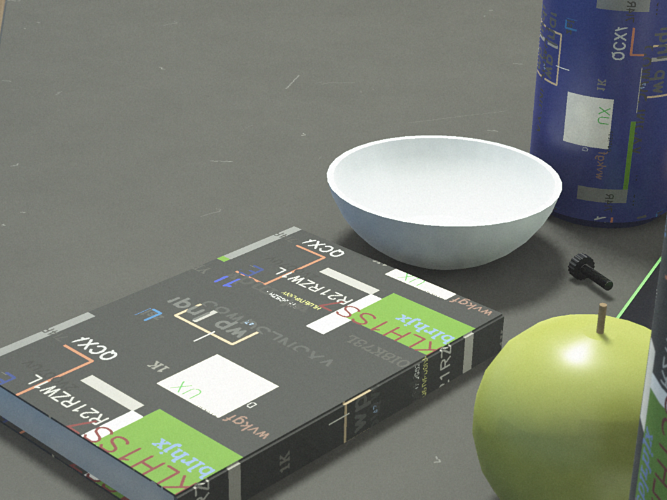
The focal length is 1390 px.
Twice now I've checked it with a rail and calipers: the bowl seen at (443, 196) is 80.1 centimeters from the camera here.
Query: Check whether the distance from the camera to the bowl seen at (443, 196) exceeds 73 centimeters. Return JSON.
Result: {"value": true}
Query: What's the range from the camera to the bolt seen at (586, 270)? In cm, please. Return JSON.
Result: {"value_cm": 72.7}
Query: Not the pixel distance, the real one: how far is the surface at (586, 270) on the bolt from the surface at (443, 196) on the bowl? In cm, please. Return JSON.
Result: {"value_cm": 11}
